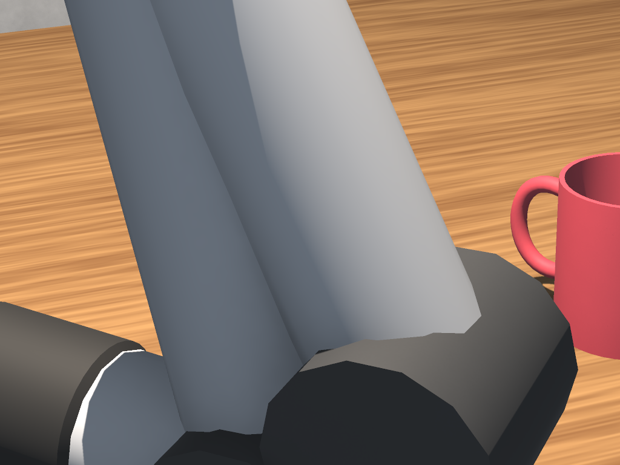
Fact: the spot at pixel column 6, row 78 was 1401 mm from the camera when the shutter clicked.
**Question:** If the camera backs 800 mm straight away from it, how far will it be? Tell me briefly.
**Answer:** It works out to 2201 mm.

